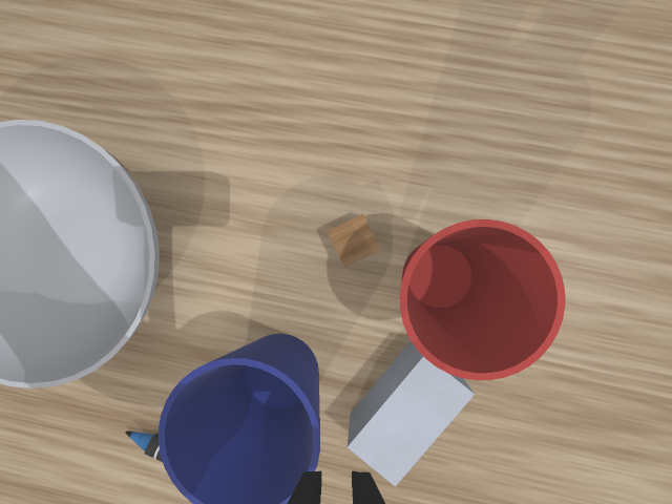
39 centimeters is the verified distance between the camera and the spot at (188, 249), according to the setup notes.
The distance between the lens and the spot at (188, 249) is 39 centimeters.
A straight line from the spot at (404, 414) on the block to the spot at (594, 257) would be 21 centimeters long.
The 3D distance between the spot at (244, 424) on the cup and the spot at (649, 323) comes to 36 centimeters.
